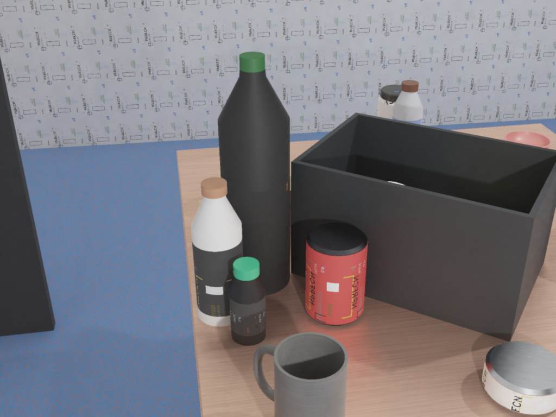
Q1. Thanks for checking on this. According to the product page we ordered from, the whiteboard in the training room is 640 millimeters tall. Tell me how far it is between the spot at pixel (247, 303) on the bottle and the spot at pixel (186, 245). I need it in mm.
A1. 259 millimeters

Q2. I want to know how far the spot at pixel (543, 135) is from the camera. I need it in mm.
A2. 1315 millimeters

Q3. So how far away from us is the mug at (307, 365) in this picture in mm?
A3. 695 millimeters

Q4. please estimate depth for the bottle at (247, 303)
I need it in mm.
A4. 786 millimeters

